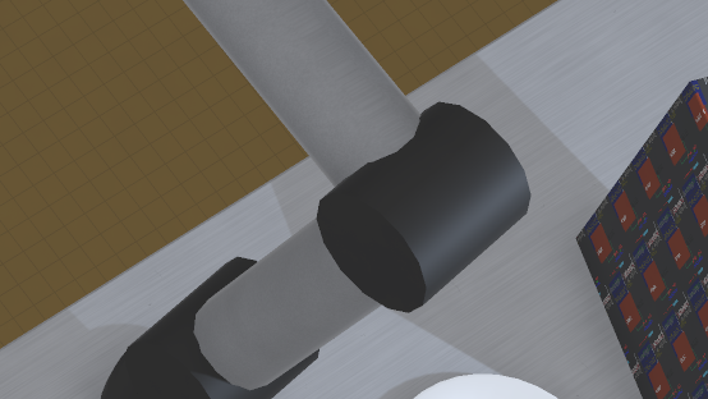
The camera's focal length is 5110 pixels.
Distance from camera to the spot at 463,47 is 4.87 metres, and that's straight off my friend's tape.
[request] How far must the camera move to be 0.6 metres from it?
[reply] 4.27 metres
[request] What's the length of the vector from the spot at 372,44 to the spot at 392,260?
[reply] 1.51 metres
